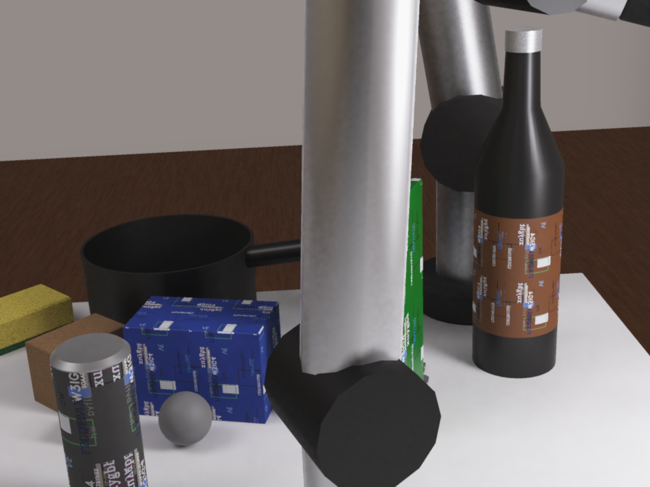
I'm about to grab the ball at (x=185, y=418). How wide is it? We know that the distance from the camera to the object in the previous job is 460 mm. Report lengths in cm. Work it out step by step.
Depth ≈ 74.9 cm
Opposite edges: (163, 403), (207, 433)
Size in pixels = √((207 - 163)² + (433 - 403)²) = 53 px
Focal length ≈ 950 px
Actual size = depth × size in pixels / focal length = 74.9 × 53 / 950 = 4.2 cm
